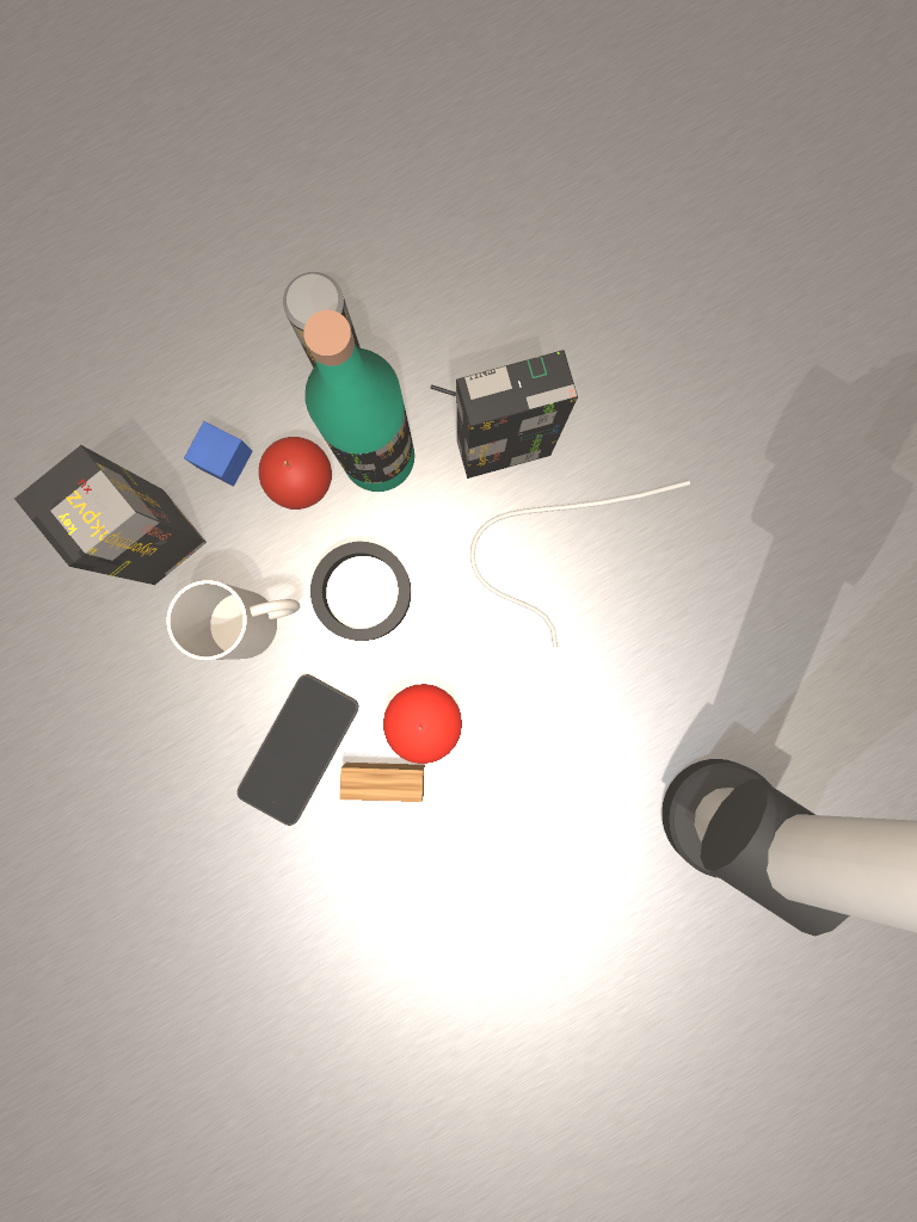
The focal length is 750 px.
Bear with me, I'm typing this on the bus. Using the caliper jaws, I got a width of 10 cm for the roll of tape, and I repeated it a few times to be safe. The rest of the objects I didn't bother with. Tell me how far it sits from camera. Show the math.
Real span ≈ 10.0 cm (as stated)
Opposite edges: (311, 591), (411, 591)
Apparent span = 411 - 311 = 100 px
Depth = focal length × real span / apparent span = 750 × 10.0 / 100 = 75.0 cm
